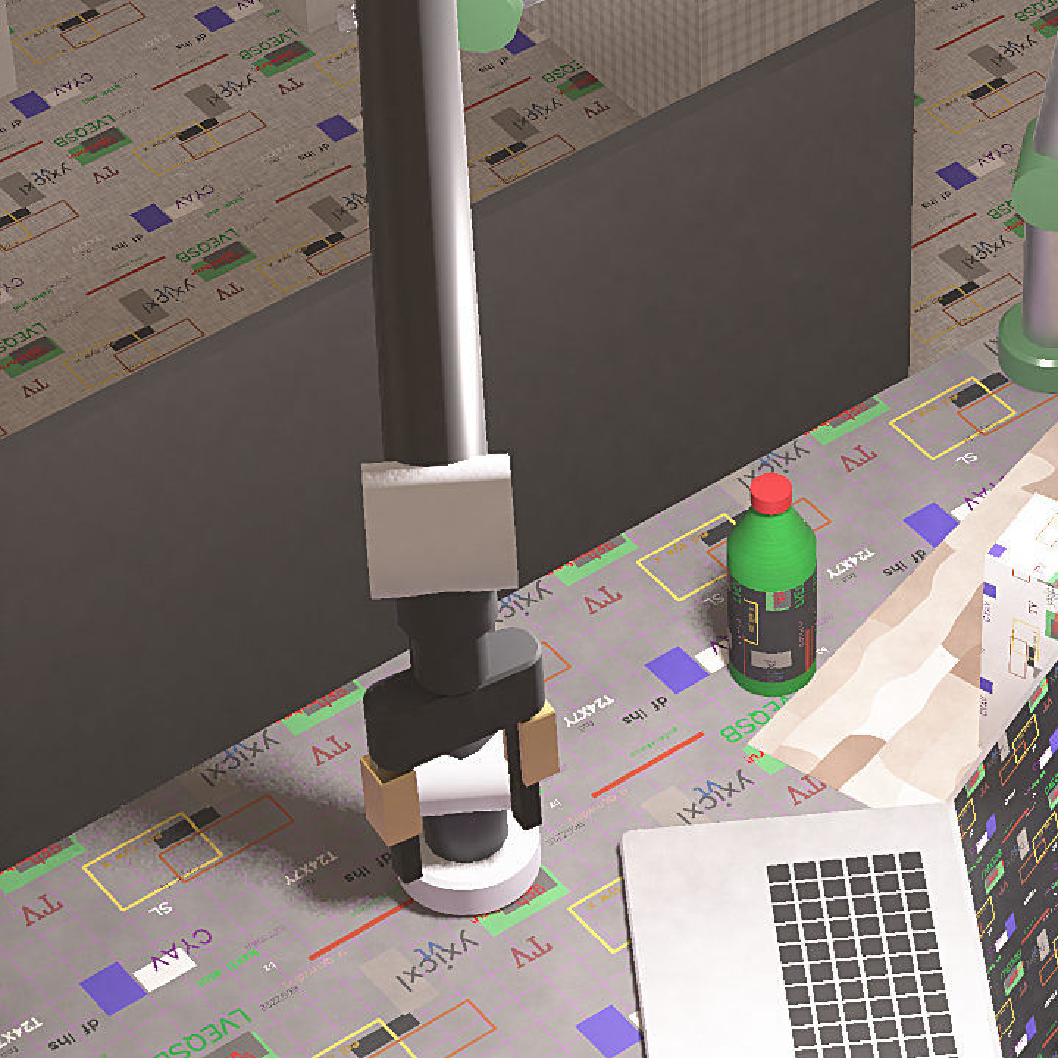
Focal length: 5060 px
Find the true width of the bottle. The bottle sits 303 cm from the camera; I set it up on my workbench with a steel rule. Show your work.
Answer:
Distance = 303.0 cm (as stated)
Edges: (728, 584), (816, 584)
Span in pixels = 816 - 728 = 88 px
Actual span = distance * span in pixels / focal length = 303.0 * 88 / 5060 = 5.3 cm
